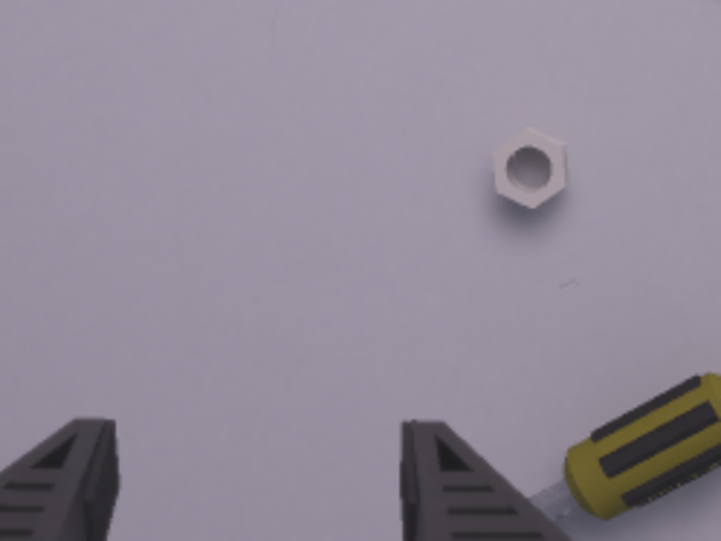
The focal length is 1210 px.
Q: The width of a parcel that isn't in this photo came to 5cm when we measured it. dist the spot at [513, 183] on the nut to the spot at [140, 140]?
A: 10cm
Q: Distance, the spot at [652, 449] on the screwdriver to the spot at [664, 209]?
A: 5cm
